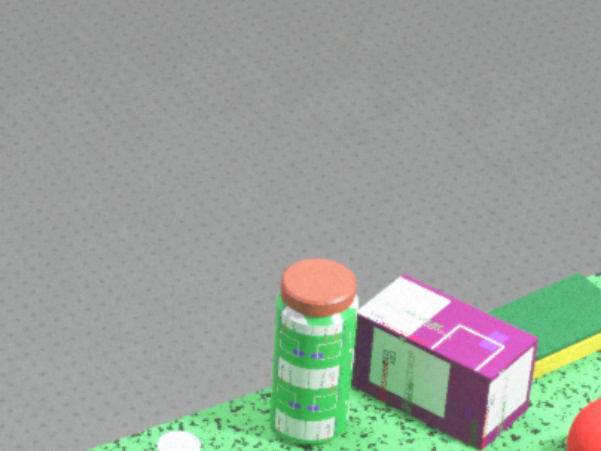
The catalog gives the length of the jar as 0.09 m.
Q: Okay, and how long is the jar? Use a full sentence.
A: The span of the jar along its longest direction is 0.09 m.
